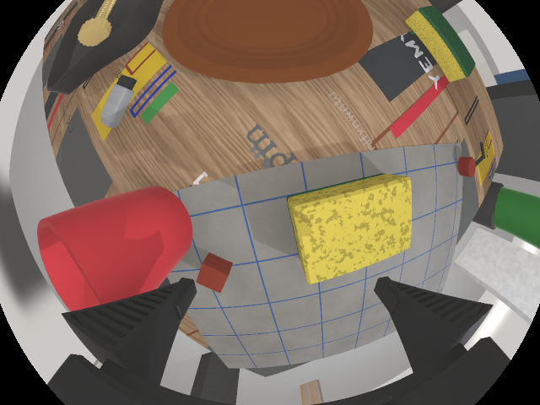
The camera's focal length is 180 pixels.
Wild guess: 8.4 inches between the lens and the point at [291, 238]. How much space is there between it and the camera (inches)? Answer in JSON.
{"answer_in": 5.8}
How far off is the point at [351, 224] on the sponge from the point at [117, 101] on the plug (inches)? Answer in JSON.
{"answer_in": 8.7}
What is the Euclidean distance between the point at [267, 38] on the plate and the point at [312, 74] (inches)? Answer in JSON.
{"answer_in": 2.3}
